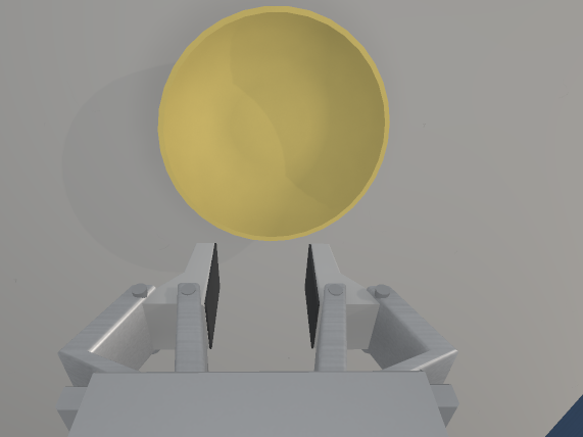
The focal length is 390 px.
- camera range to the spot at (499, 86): 278 millimetres.
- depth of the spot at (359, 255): 313 millimetres.
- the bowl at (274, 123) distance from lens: 256 millimetres.
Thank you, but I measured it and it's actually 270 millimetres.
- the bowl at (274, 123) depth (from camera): 270 millimetres.
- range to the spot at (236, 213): 267 millimetres.
